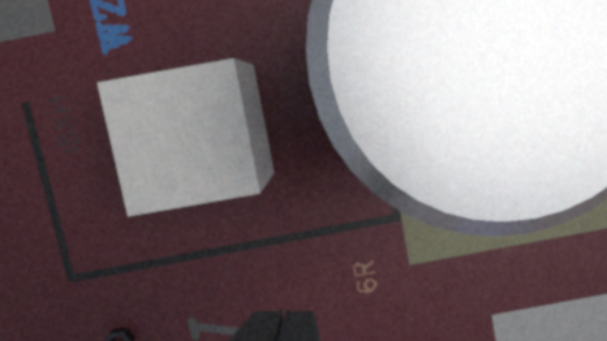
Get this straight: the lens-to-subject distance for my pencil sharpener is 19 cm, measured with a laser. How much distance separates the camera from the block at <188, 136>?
Approximately 16.8 cm
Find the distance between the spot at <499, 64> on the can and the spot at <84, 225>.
Approximately 17.9 cm
